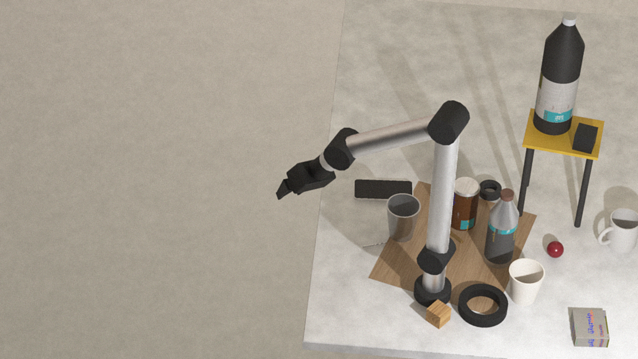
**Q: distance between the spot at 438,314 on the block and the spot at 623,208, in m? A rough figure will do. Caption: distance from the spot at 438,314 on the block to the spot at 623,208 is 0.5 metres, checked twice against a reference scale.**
0.5

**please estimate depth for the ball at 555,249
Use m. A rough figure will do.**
3.4

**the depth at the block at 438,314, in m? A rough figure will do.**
3.3

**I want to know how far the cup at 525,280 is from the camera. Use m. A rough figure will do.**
3.3

